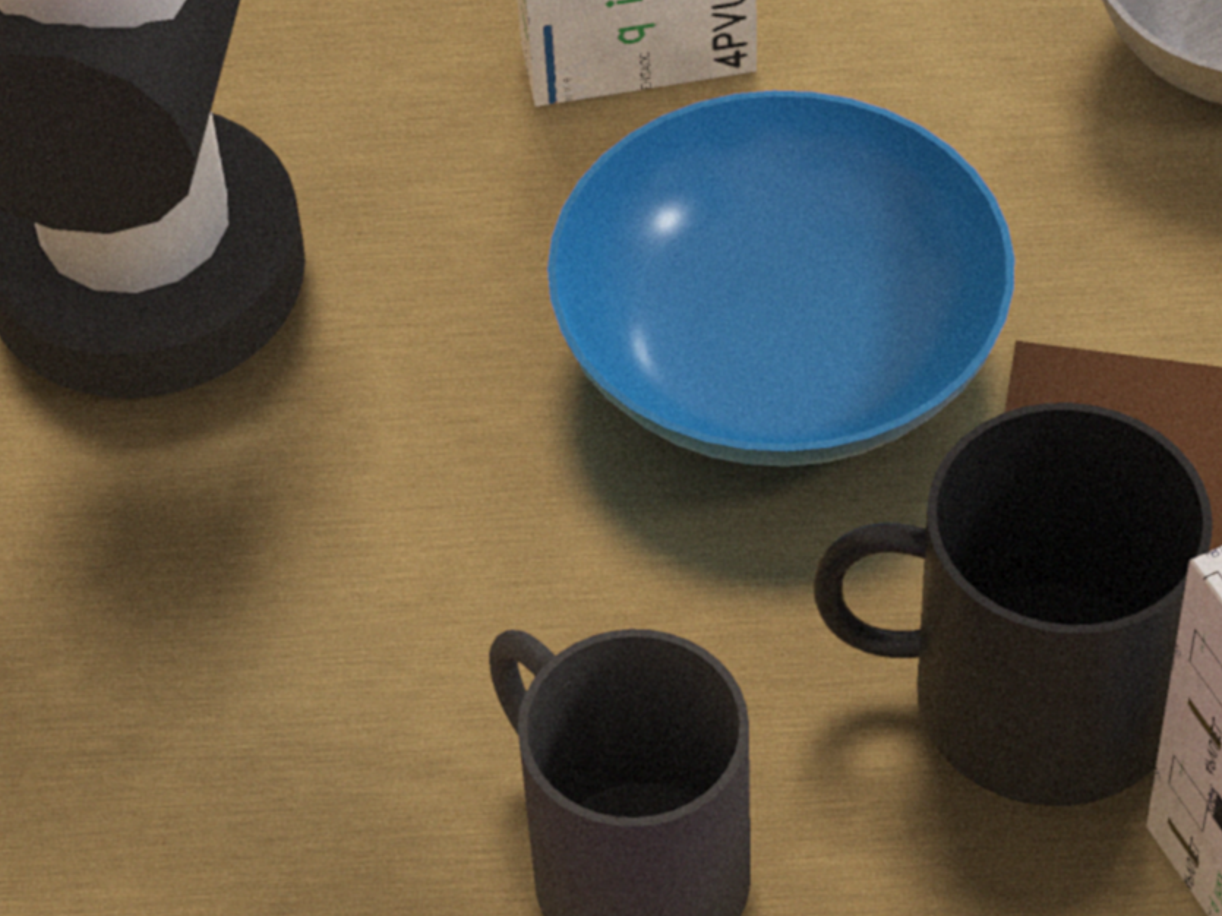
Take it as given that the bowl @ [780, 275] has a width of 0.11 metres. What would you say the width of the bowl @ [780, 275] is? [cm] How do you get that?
True span: about 11.0 cm (given)
Answer: 11.0 cm
